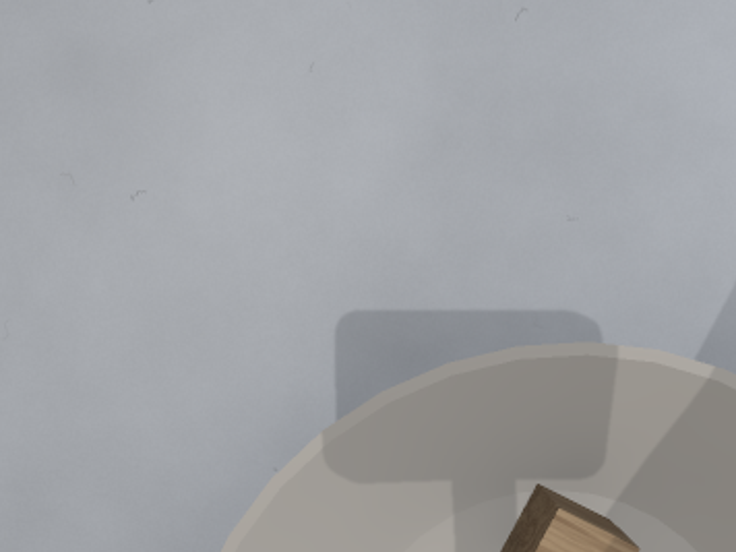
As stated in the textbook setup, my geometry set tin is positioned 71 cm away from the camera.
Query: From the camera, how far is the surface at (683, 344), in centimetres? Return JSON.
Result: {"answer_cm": 22.2}
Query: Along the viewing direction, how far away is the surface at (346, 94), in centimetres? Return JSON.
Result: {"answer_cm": 21.7}
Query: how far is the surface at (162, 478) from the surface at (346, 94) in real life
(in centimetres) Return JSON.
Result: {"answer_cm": 10.8}
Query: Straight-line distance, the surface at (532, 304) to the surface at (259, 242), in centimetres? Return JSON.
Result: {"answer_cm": 7.1}
